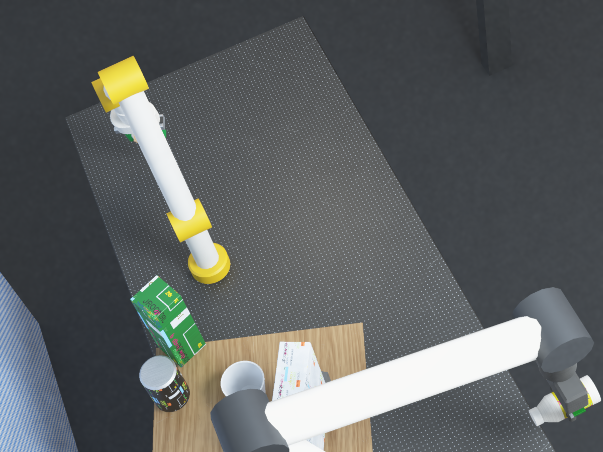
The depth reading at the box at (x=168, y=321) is 8 feet.
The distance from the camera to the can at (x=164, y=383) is 7 feet.
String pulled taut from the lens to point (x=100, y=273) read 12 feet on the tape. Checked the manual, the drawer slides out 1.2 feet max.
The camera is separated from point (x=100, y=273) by 12 feet.
